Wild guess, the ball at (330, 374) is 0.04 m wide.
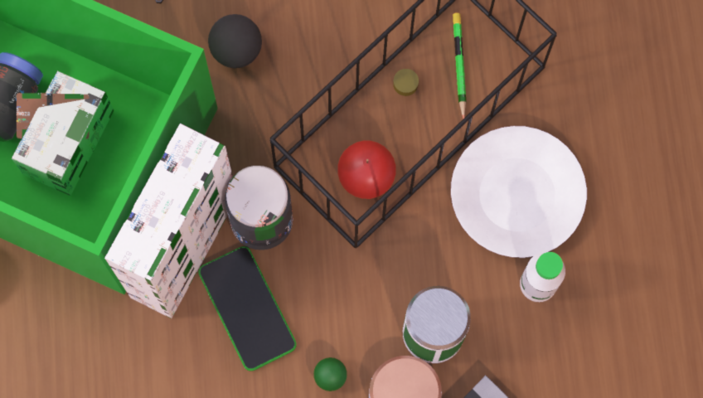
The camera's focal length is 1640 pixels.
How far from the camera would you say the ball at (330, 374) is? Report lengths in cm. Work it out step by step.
True size ≈ 3.9 cm
Edge pixels: (318, 385), (342, 362)
Size in pixels = √((342 - 318)² + (385 - 362)²) = 33 px
Depth = focal length × true size / size in pixels = 1640 × 3.9 / 33 = 193.8 cm
